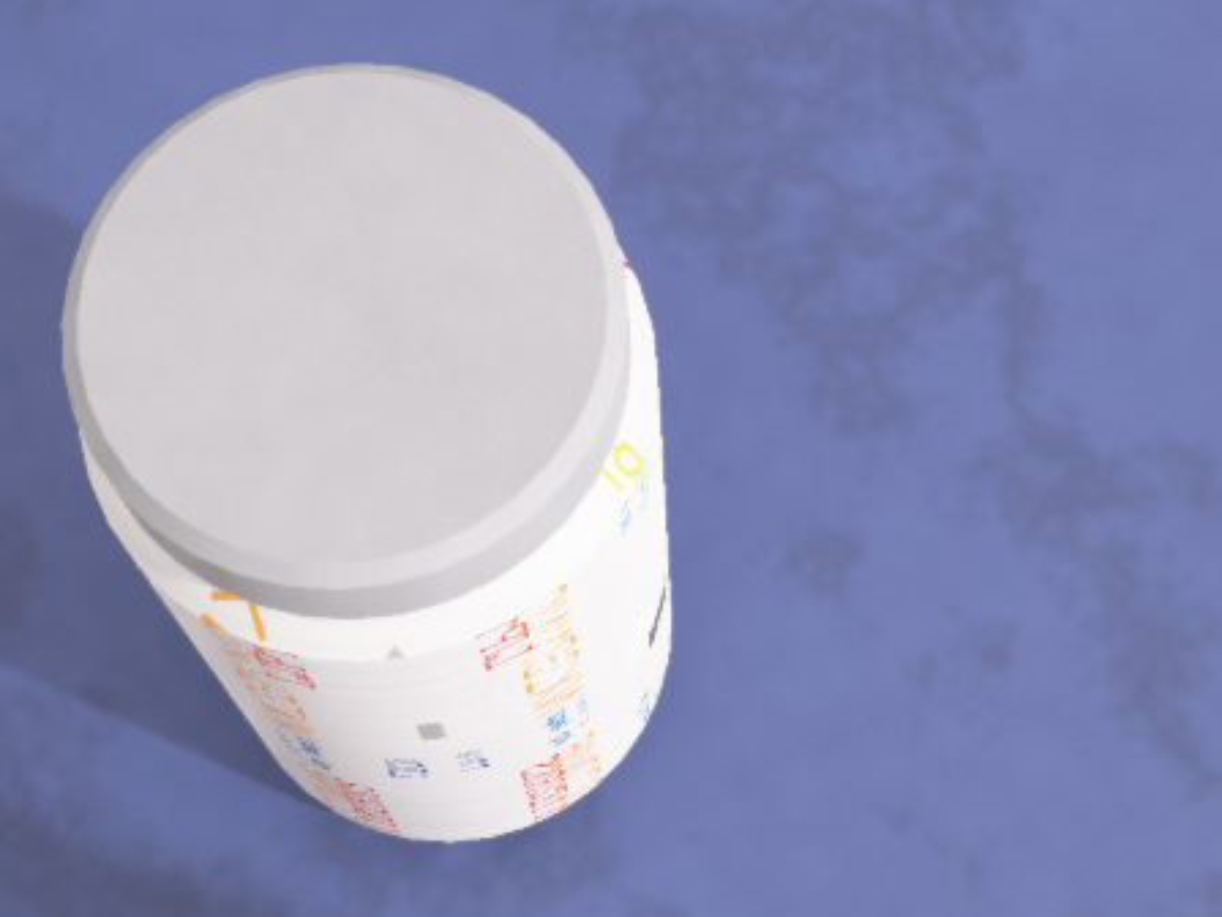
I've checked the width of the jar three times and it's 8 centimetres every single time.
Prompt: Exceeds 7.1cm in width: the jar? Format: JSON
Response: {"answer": true}

